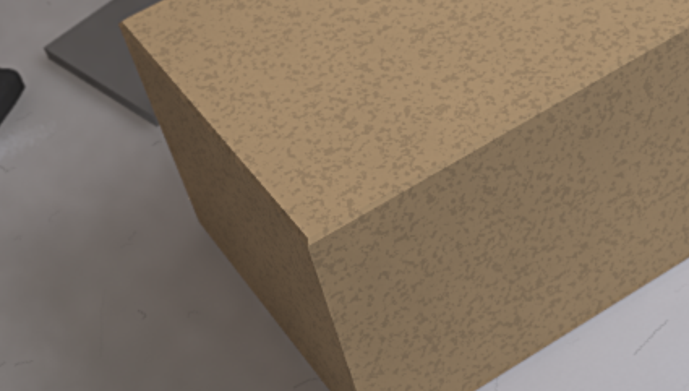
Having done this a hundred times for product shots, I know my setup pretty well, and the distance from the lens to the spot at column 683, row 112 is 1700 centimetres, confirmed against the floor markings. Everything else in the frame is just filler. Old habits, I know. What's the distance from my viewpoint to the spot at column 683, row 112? I think there's been a mix-up: it looks like 28.2 centimetres, not 1700 centimetres.
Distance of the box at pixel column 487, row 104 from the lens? 26.5 centimetres
